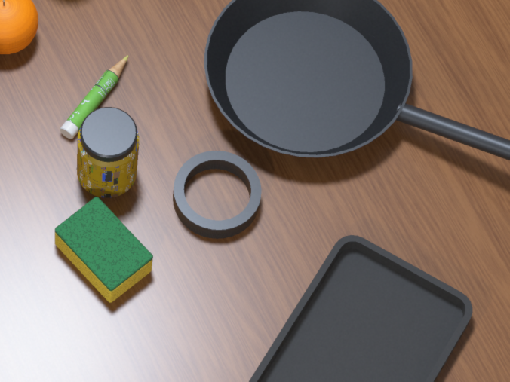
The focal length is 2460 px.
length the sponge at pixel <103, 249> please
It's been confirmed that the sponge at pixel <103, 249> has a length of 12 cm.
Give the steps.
Actual size = 12.0 cm (from the question)
There's nothing to calculate: the length is 12.0 cm.
